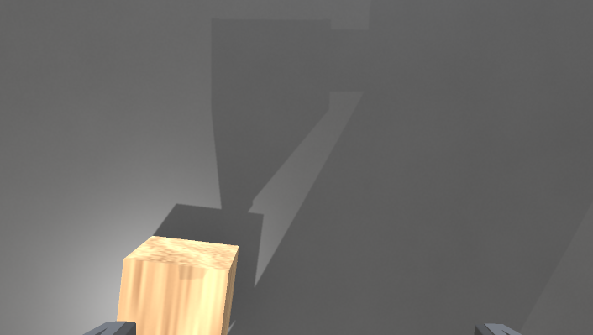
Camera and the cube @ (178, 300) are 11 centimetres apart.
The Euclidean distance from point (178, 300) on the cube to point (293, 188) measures 4 centimetres.
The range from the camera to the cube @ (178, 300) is 11 centimetres.
